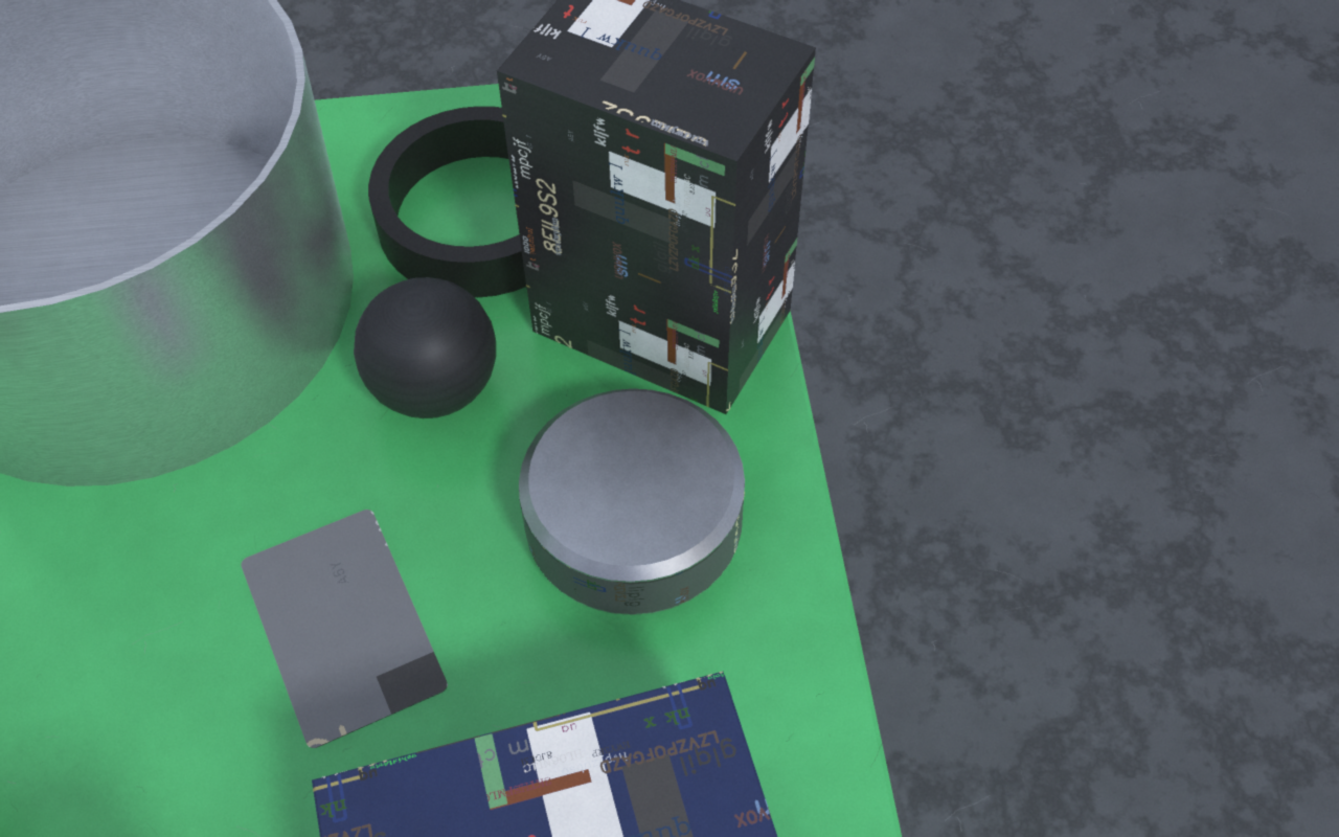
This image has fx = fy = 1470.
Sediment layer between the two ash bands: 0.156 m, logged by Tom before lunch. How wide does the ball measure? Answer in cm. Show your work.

Distance from the camera ≈ 57.7 cm
Edges: (354, 347), (496, 347)
Size in the image = 496 - 354 = 142 px
True size = distance from the camera · size in the image / focal length = 57.7 · 142 / 1470 = 5.6 cm
